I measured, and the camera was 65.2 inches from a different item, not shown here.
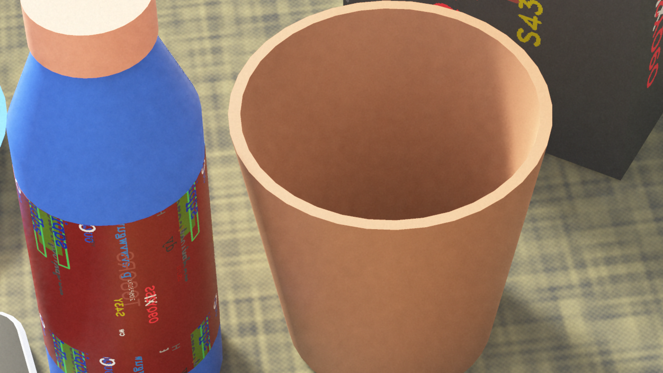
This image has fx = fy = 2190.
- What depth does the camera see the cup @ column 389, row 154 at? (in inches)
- approximately 23.2 inches
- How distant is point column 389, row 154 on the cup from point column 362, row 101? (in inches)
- approximately 0.8 inches
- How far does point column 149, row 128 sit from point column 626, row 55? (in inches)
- approximately 6 inches
